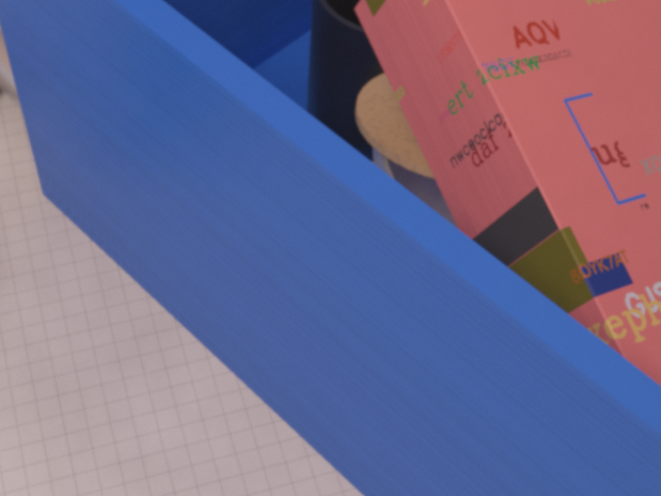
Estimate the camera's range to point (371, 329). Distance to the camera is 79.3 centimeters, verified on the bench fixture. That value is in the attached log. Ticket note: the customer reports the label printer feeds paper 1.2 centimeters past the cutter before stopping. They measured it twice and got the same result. 79.3 centimeters.
